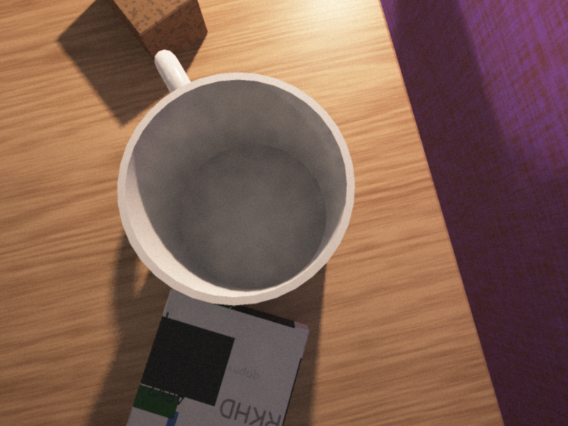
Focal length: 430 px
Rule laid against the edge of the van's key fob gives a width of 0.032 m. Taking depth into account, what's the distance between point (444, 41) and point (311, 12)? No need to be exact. About 0.13 m.
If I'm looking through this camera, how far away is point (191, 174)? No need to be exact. About 0.25 m.
